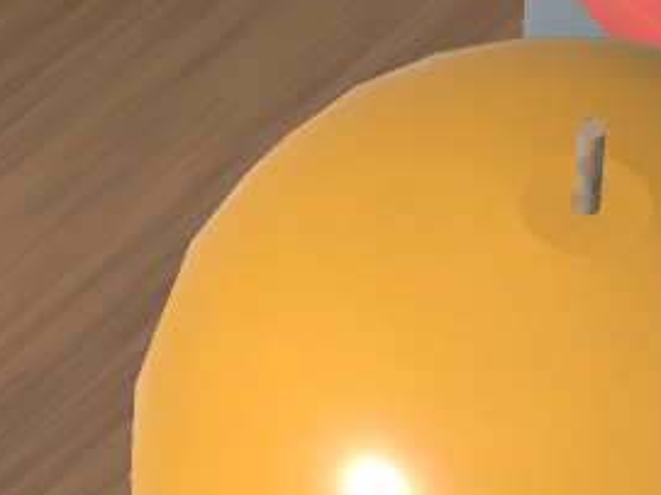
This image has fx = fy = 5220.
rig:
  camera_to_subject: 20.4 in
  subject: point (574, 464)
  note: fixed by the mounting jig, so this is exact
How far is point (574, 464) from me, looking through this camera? 20.4 in
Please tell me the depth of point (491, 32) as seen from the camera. Approx. 26.2 in
